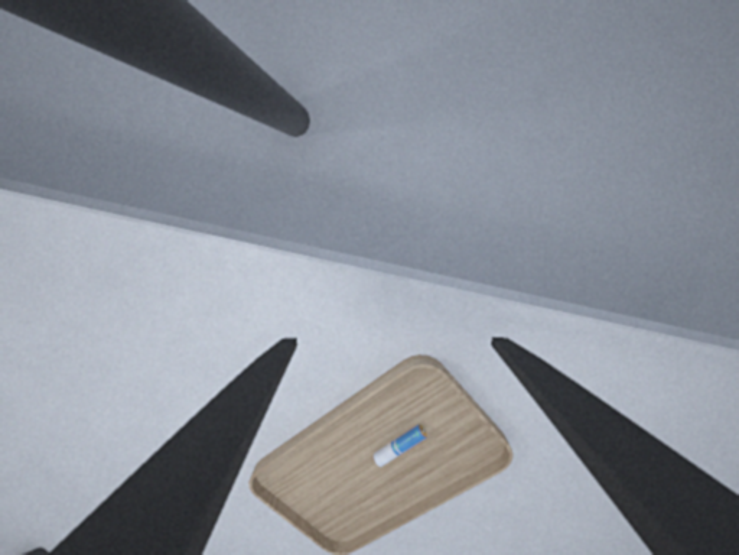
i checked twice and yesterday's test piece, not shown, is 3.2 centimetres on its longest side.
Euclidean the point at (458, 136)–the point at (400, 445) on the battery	87 centimetres
